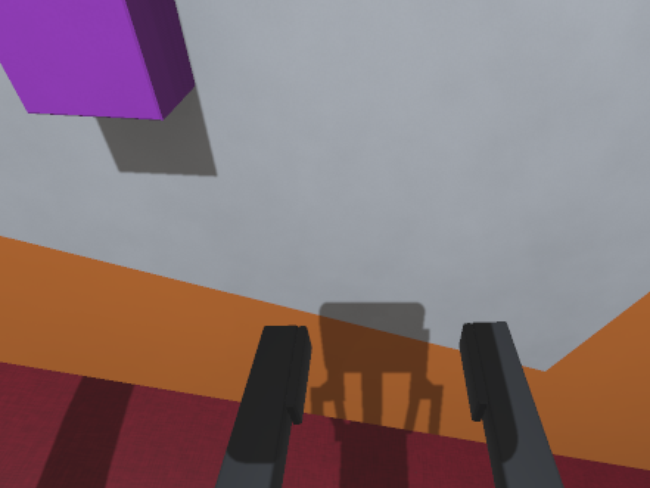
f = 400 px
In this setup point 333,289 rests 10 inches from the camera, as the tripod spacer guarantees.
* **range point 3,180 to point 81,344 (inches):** 6
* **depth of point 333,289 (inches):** 10
